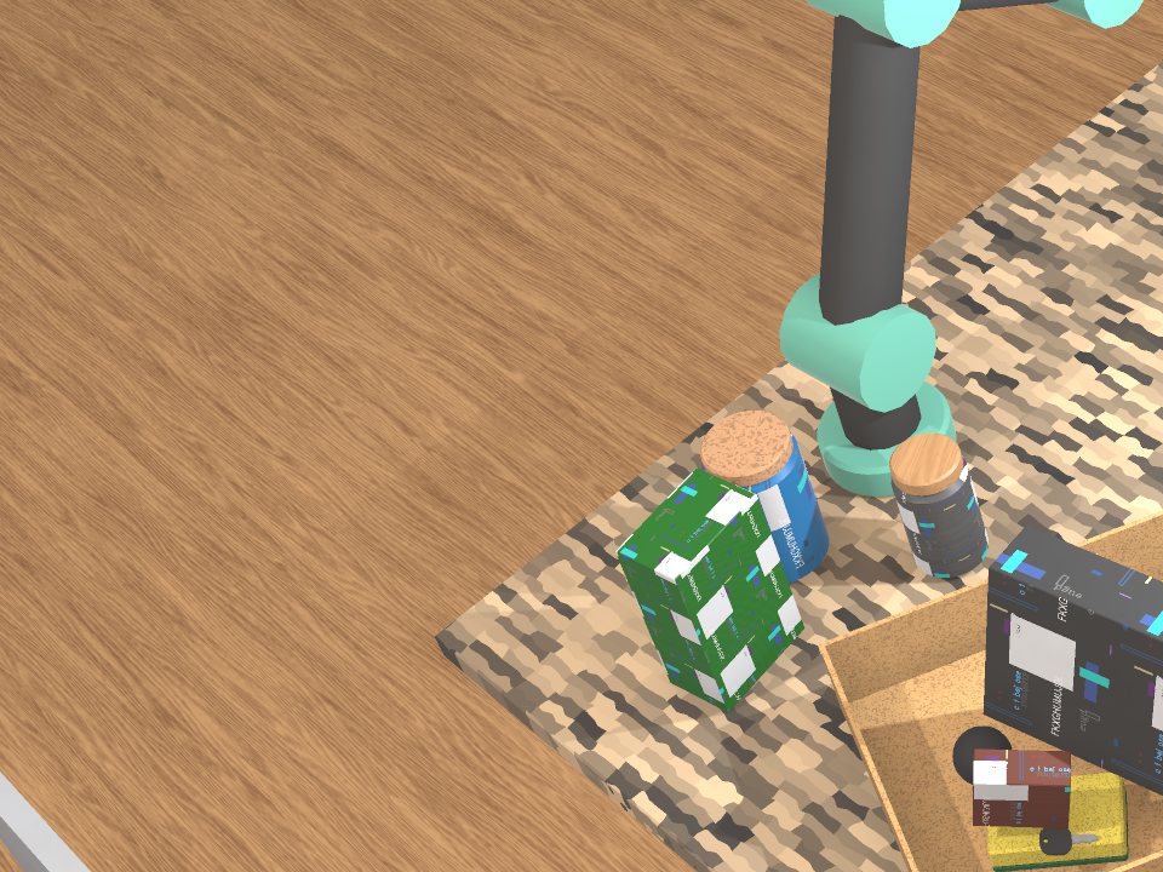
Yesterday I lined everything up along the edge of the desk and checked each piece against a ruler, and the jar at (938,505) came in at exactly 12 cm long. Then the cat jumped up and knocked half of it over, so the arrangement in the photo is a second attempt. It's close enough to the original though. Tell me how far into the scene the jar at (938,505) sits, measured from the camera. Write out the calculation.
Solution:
Actual size = 12.0 cm (given)
Endpoints: (917, 434), (958, 575)
Apparent size = √((958 - 917)² + (575 - 434)²) = 147 px
Focal length ≈ 2770 px
Depth = focal length × actual size / apparent size = 2770 × 12.0 / 147 = 226.1 cm
